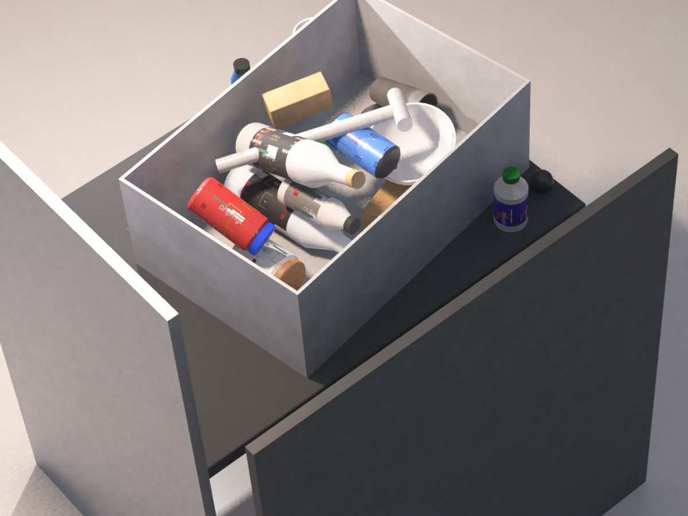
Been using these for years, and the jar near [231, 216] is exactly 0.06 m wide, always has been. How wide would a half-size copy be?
Going by the figure you gave, it's 0.03 m.

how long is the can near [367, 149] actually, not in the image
It's 0.09 m long.

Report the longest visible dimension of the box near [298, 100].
It's 0.1 m long.

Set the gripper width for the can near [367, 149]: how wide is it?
0.06 m

